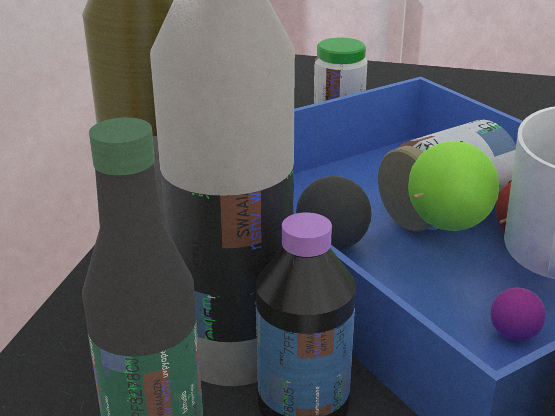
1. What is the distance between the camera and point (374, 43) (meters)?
3.386 m from the camera.
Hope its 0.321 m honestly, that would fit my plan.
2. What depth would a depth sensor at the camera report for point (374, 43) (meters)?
3.386 m or so.
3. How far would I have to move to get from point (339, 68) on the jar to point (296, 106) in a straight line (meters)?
It's about 0.118 m.
